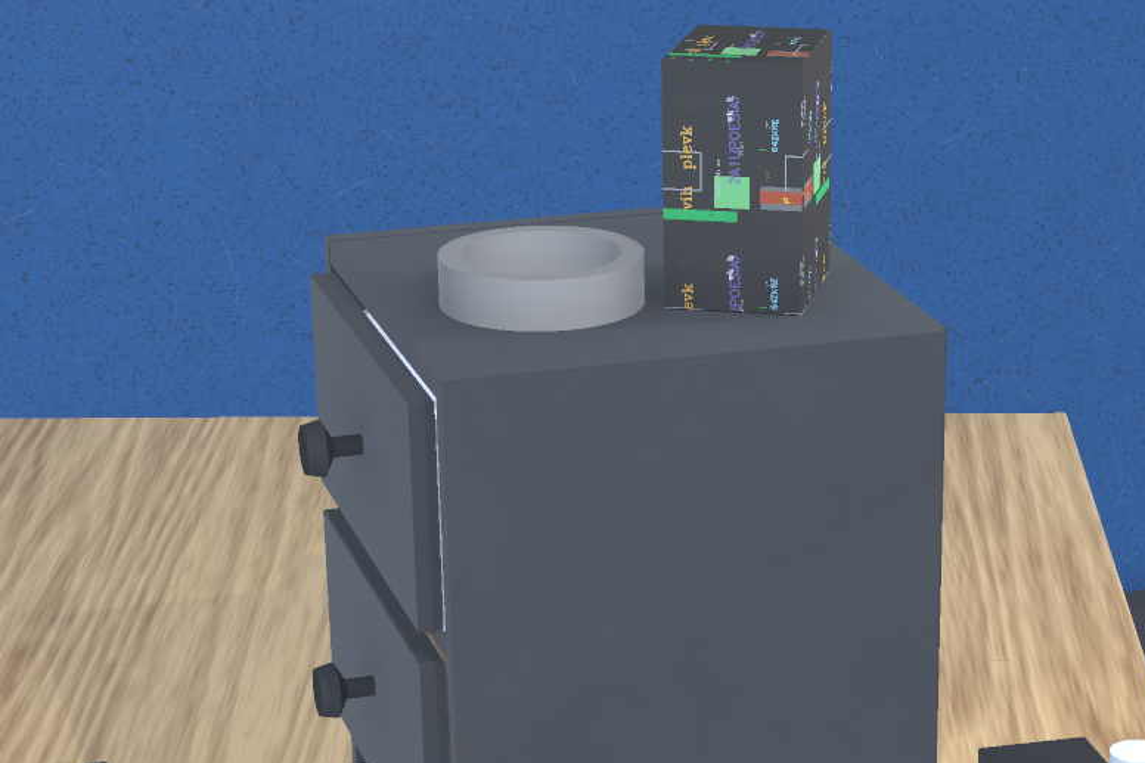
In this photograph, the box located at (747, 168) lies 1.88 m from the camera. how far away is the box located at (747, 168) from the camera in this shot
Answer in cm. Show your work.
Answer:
Depth = 188.0 cm (as stated)
So the depth is 188.0 cm.
